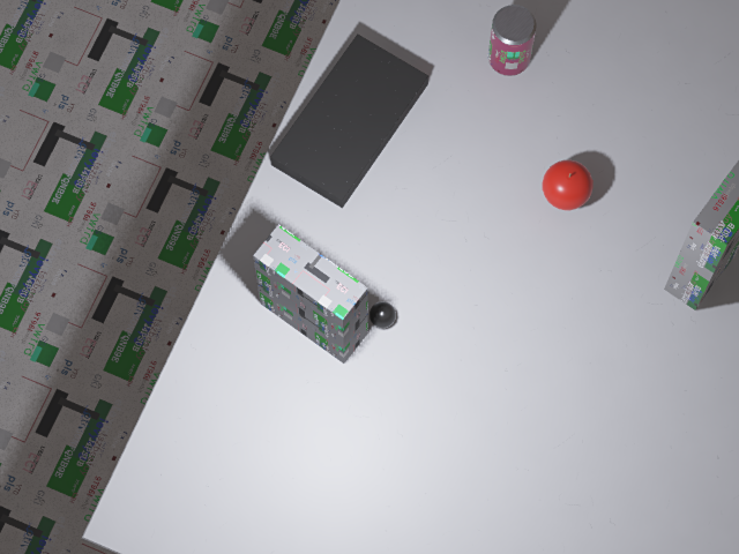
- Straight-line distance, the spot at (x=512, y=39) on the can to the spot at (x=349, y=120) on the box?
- 27 centimeters or so.
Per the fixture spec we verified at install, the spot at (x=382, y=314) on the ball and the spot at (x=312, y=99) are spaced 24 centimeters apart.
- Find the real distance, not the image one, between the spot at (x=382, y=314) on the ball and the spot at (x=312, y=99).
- It comes to 24 centimeters.
